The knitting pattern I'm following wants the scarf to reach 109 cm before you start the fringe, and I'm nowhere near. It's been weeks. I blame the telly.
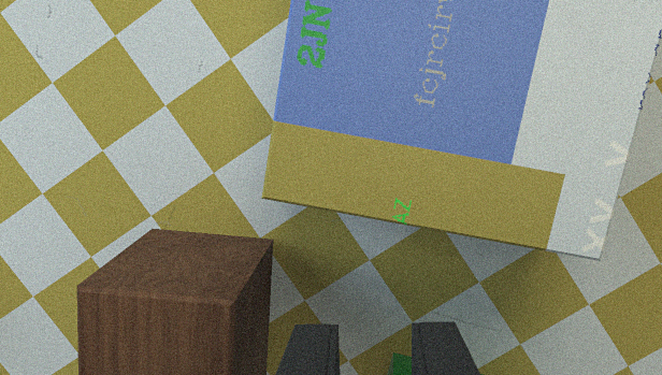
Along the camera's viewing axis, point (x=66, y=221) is 26 cm out.
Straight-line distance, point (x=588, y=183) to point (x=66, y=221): 18 cm.
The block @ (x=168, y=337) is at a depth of 20 cm.
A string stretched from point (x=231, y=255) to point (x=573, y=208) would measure 11 cm.
